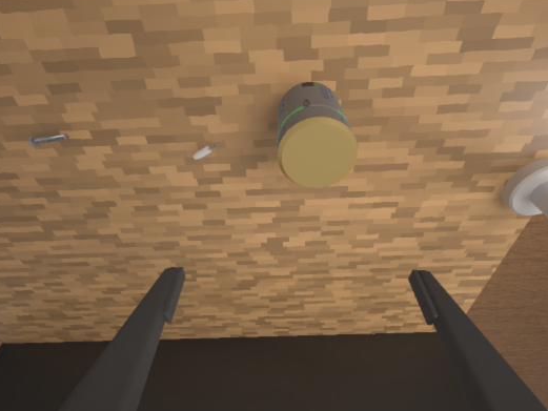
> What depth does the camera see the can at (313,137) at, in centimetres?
Maybe 24.9 centimeters.
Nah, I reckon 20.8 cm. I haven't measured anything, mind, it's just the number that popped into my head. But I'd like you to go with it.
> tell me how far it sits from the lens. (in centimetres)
The depth is 24.9 centimeters.
